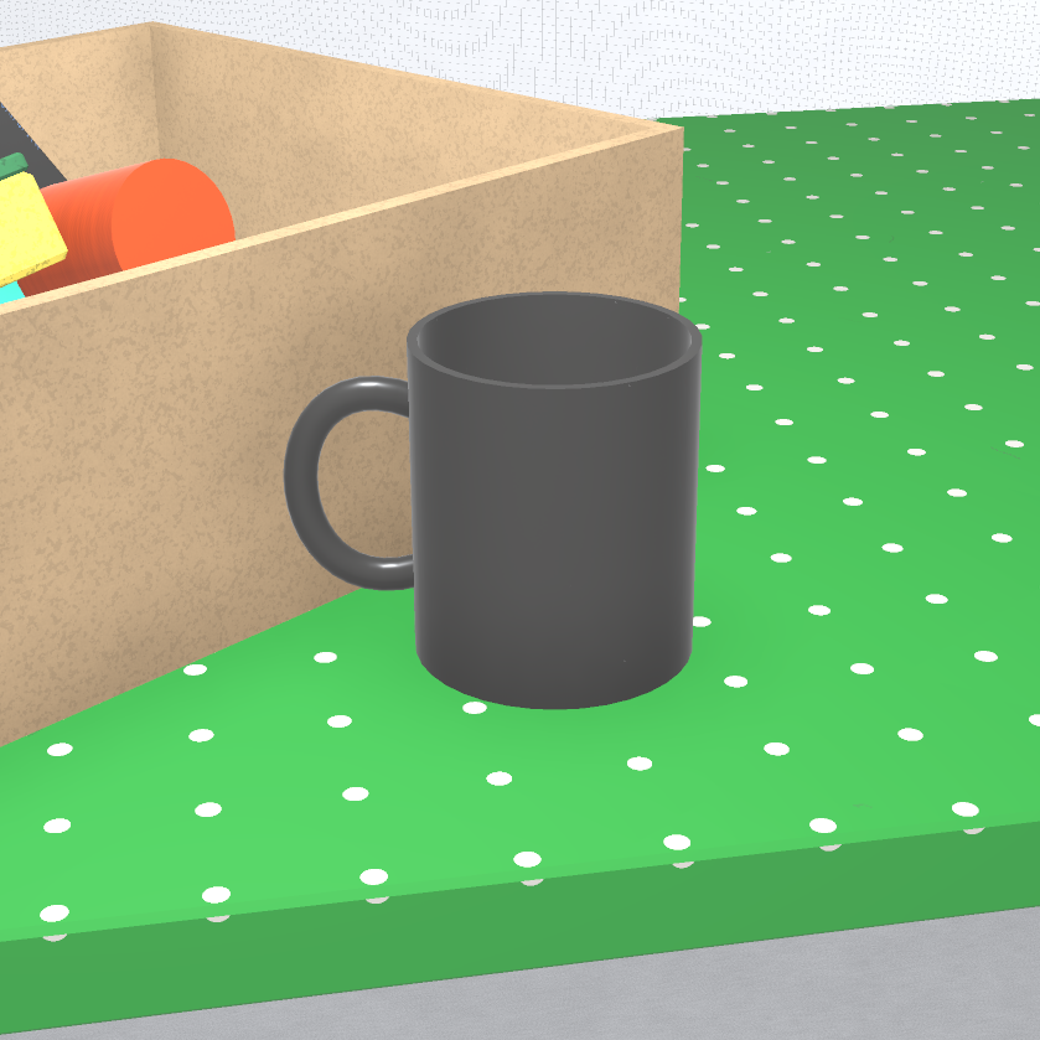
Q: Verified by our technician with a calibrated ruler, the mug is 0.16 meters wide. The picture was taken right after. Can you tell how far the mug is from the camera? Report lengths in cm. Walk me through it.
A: Physical size = 16.0 cm (as stated)
Edge pixels: (283, 491), (696, 505)
Apparent size = √((696 - 283)² + (505 - 491)²) = 413 px
Focal length ≈ 2000 px
Distance = focal length · physical size / apparent size = 2000 · 16.0 / 413 = 77.5 cm
